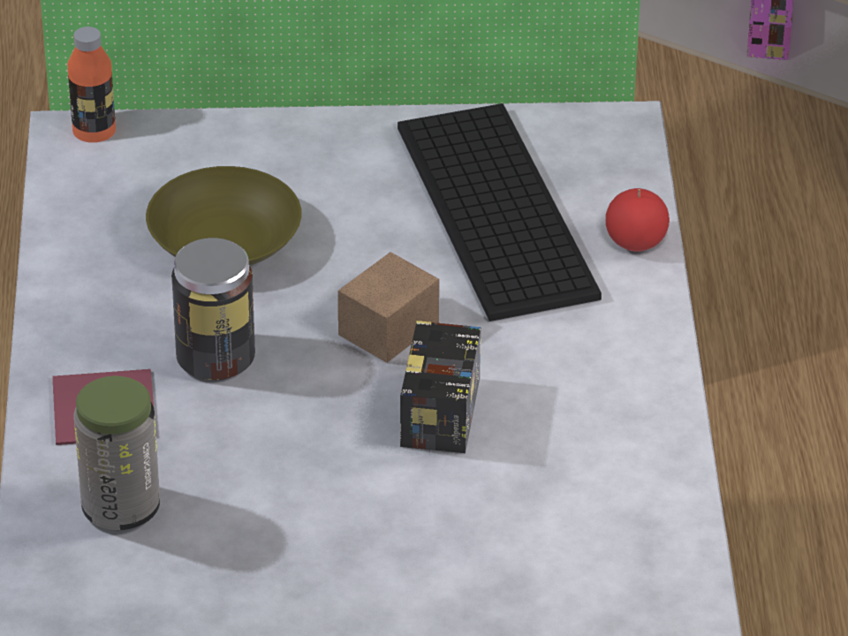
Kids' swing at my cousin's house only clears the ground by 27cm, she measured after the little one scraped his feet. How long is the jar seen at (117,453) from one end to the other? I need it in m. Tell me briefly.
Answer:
Estimated 0.16 metres.
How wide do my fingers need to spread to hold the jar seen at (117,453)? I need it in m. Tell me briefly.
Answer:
Looks like 0.08 metres.
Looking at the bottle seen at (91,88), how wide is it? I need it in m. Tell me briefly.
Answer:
Roughly 0.05 metres.
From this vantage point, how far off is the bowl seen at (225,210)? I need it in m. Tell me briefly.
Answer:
The bowl seen at (225,210) sits about 3.79 metres away.
